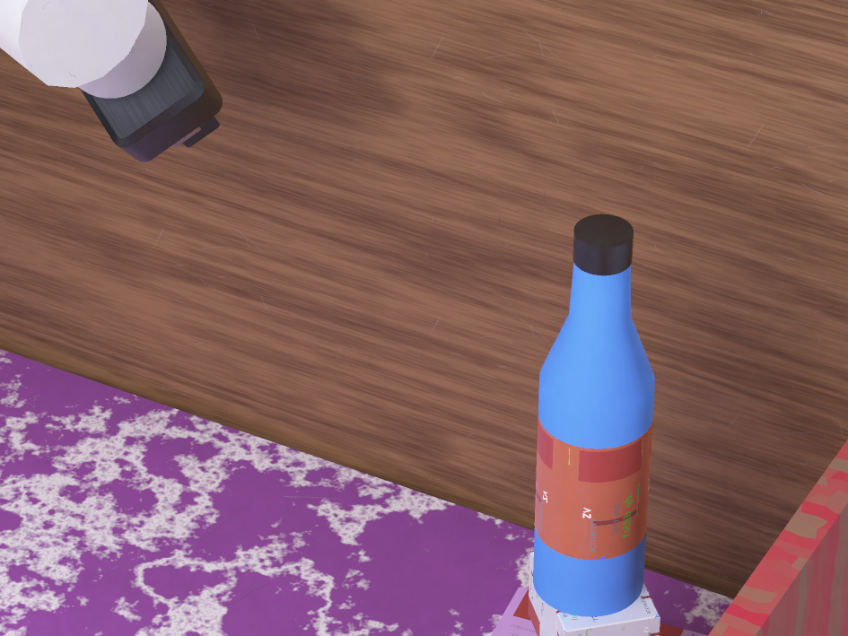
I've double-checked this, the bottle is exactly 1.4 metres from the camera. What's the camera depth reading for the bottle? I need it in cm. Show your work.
Distance ≈ 140.0 cm (from the question)
No estimate is needed, so the answer is 140.0 cm.
